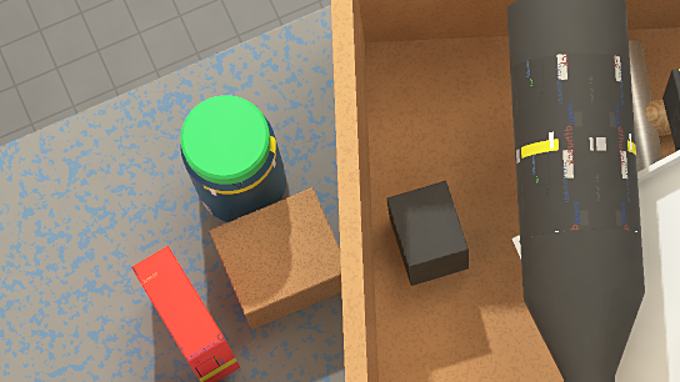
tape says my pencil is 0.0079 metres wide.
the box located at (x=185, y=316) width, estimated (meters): 0.03
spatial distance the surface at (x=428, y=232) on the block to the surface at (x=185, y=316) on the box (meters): 0.17
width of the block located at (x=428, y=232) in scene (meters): 0.04
